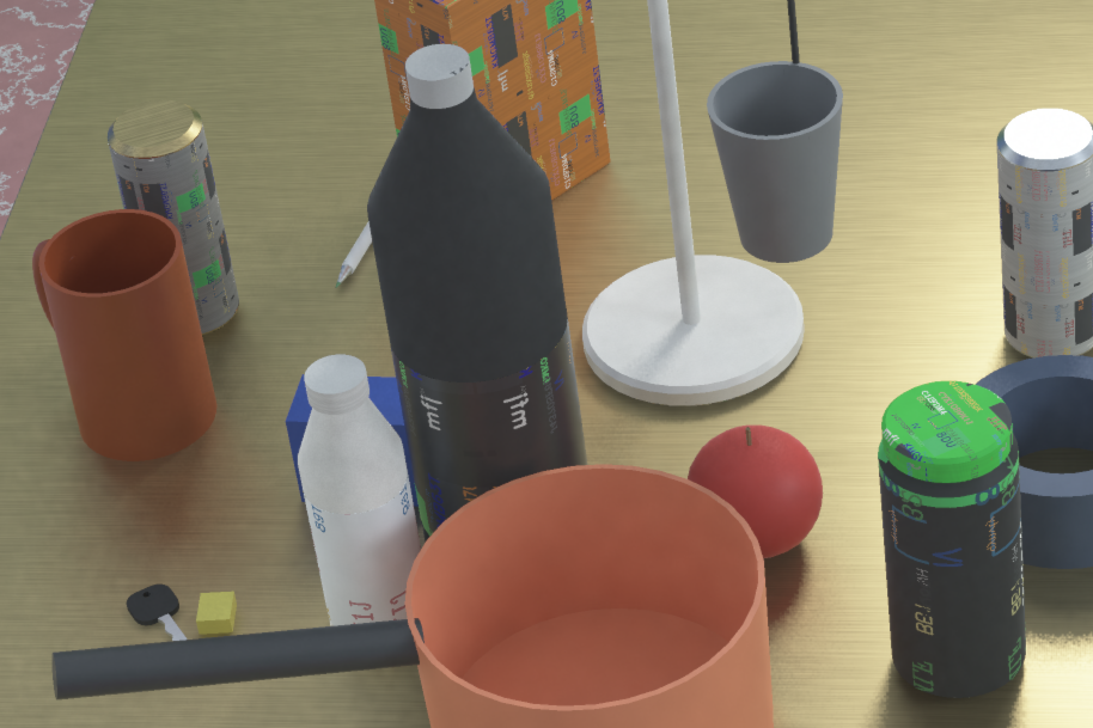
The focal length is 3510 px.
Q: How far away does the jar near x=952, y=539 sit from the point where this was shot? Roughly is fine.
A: 162 cm from the camera.
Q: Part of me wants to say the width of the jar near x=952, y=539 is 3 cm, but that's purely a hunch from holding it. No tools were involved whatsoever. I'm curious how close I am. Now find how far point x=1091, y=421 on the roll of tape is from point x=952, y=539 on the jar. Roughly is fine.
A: Straight line: 22 cm.
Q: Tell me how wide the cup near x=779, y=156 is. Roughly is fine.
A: Just about 6 cm.
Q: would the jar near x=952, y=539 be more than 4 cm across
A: Yes.
